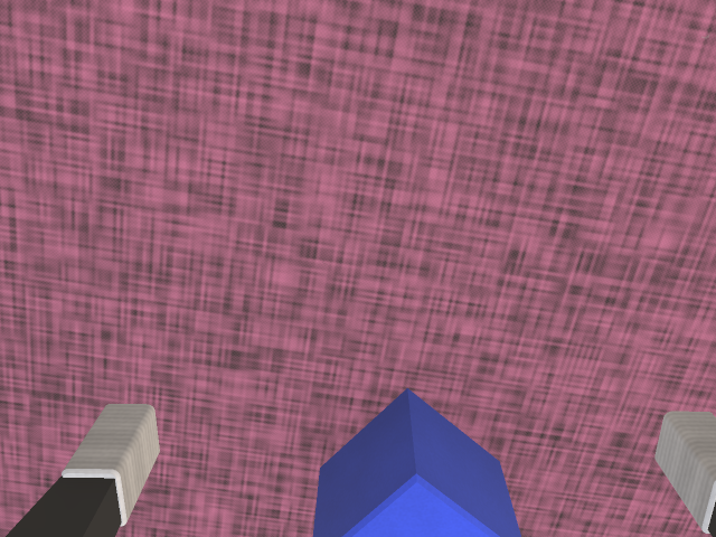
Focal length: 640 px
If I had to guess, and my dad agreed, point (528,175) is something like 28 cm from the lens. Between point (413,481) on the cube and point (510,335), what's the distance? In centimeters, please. 5
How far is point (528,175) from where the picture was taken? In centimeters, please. 16
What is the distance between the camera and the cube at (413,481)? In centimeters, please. 15
